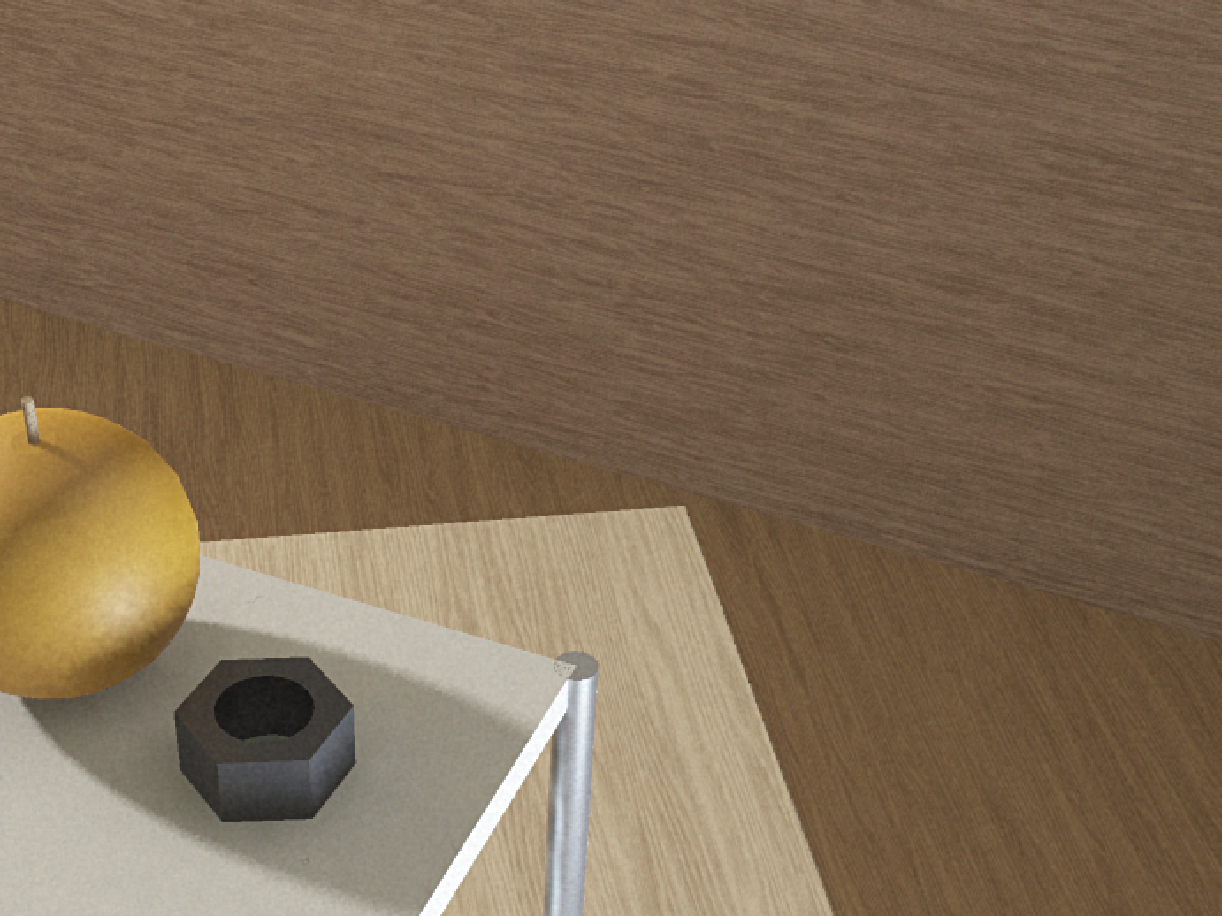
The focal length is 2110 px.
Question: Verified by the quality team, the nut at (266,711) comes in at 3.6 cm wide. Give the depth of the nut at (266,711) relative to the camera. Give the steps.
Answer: True span = 3.6 cm (given)
Endpoints: (177, 743), (353, 735)
Apparent span = √((353 − 177)² + (743 − 735)²) = 176 px
Depth = focal length × true span / apparent span = 2110 × 3.6 / 176 = 43.2 cm
